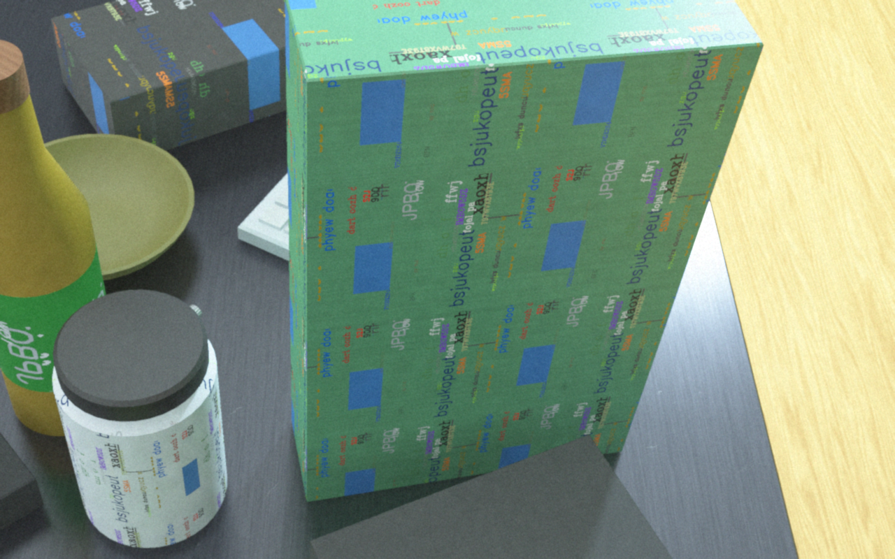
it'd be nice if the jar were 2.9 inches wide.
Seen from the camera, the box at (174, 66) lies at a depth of 30.6 inches.
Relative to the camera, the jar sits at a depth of 20.5 inches.
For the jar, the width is 2.8 inches.
